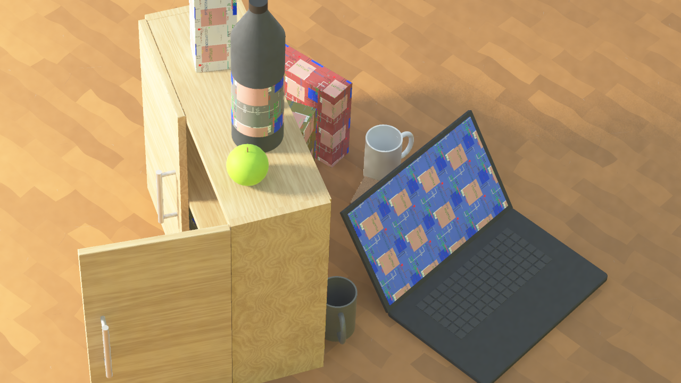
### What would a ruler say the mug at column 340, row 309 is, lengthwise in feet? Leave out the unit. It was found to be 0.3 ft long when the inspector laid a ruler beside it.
0.3

